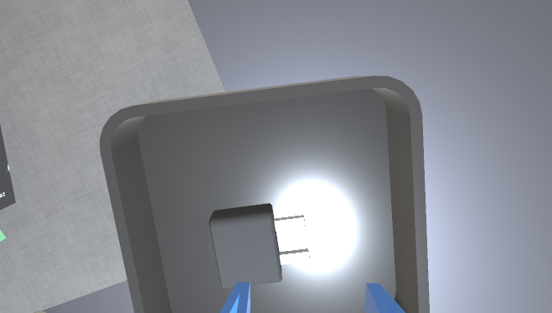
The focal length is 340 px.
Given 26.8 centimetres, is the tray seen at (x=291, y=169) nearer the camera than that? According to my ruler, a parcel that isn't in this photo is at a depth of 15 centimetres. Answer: yes
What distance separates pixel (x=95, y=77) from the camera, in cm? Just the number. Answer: 19.8
